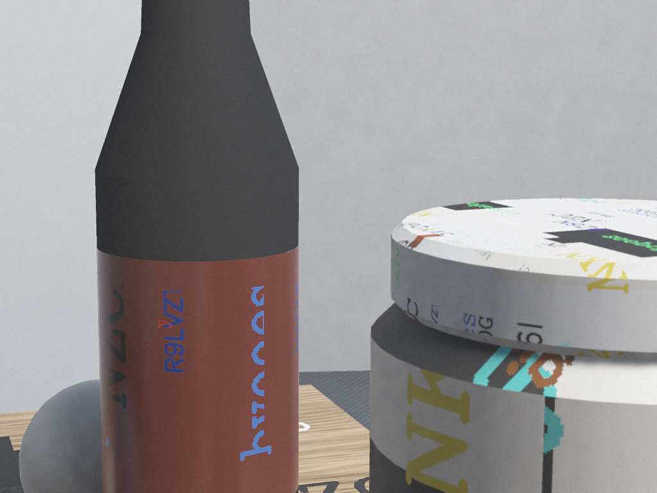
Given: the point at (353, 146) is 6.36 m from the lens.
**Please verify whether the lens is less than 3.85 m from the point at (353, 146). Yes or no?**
No

